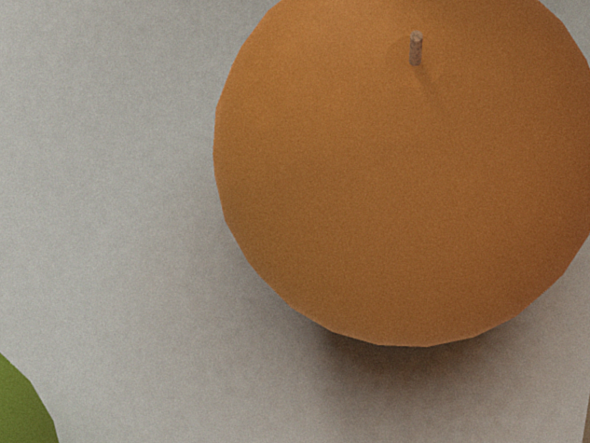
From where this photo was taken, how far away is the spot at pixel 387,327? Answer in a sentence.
The distance between the lens and the spot at pixel 387,327 is 57.5 cm.
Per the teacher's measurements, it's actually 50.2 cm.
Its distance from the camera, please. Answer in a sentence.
The camera depth at the spot at pixel 387,327 is 50.2 cm.
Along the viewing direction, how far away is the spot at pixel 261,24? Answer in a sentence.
Along the camera's viewing axis, the spot at pixel 261,24 is 51.1 cm out.
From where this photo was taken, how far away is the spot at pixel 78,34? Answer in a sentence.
The z-distance from the camera to the spot at pixel 78,34 is 56.8 cm.
